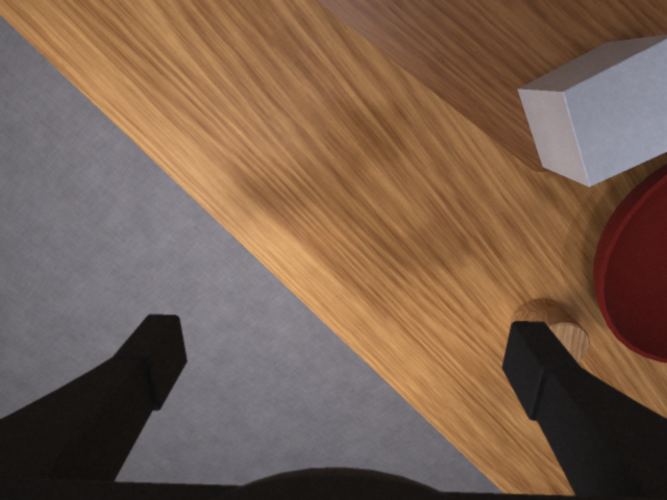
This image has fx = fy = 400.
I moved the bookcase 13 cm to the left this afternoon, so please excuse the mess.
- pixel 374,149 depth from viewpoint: 24 cm
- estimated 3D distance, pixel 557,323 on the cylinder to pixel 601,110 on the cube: 13 cm
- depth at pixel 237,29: 22 cm
